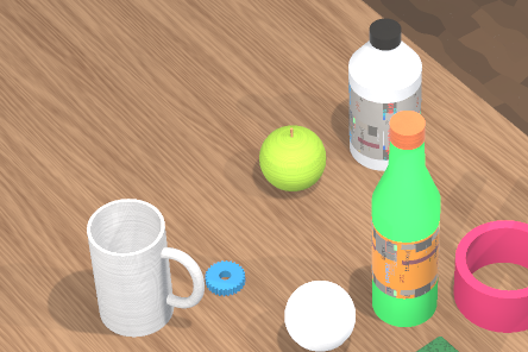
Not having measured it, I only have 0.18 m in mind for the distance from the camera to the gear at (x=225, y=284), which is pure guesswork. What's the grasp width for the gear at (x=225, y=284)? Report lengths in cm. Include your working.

Depth ≈ 191.2 cm
Opposite edges: (206, 278), (244, 278)
Size in pixels = 244 - 206 = 38 px
Focal length ≈ 2070 px
Real size = depth · size in pixels / focal length = 191.2 · 38 / 2070 = 3.5 cm
